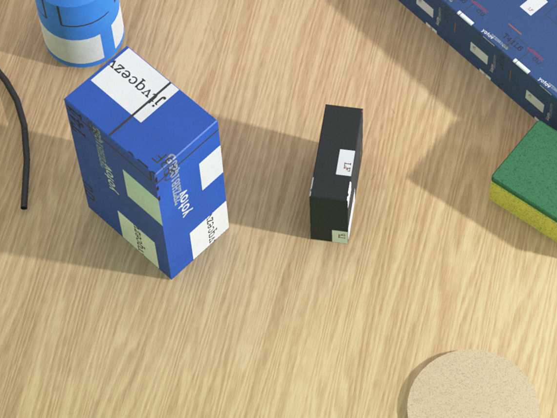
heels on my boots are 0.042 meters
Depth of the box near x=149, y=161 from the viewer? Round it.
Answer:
Somewhere near 1.4 meters.
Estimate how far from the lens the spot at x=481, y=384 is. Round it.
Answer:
Approximately 1.5 meters.
